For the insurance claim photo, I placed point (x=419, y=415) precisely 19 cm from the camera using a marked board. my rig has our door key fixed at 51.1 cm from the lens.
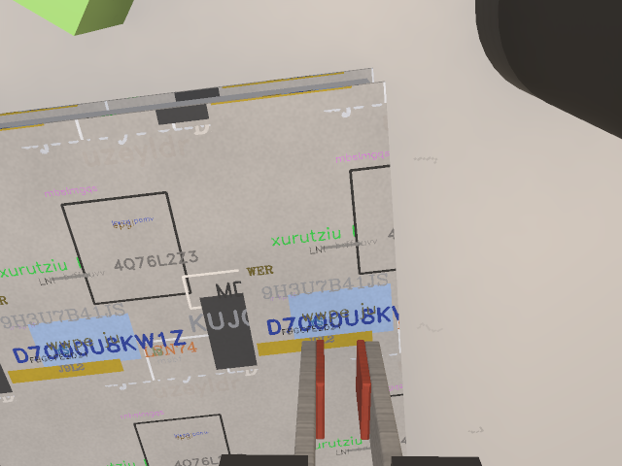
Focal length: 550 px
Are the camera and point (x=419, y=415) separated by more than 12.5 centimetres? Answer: Yes.
